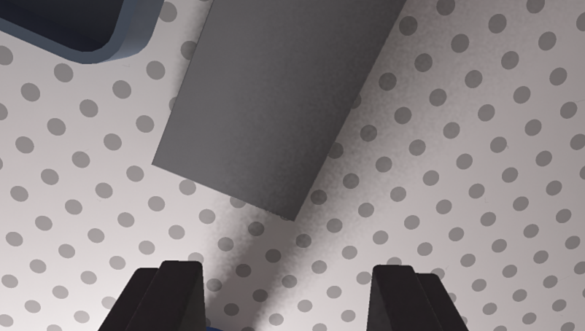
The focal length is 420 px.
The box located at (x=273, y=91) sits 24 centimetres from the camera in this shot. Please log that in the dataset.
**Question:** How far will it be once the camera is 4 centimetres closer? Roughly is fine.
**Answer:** That would be 20 centimetres.

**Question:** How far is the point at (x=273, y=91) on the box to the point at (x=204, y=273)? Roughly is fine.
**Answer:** Straight line: 15 centimetres.

